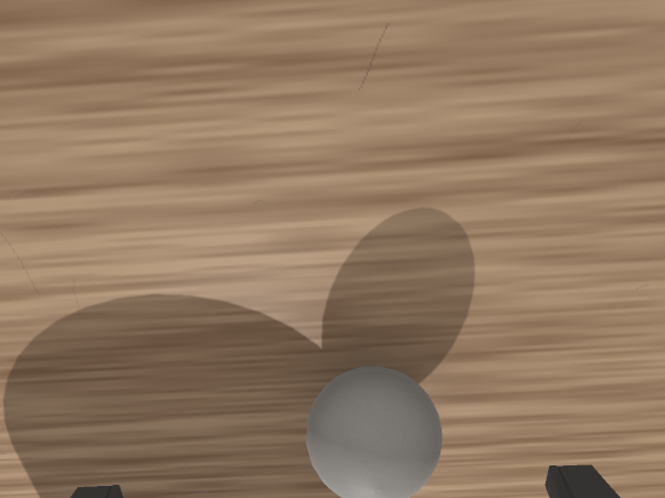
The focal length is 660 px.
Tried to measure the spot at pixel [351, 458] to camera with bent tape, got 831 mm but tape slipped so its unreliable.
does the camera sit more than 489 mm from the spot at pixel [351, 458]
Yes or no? no
